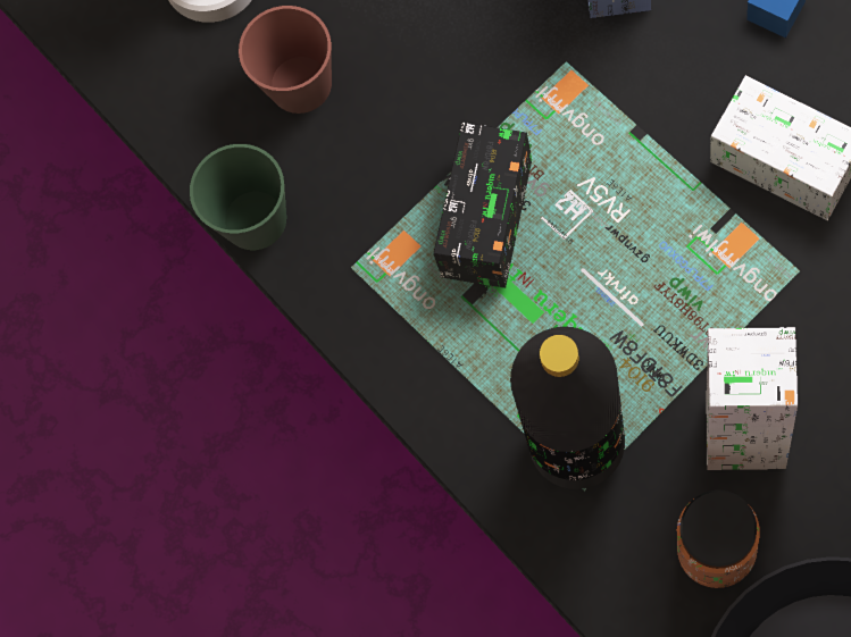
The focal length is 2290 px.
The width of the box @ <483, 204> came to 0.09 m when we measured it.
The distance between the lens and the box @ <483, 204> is 2.71 m.
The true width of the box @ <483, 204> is 0.09 m.
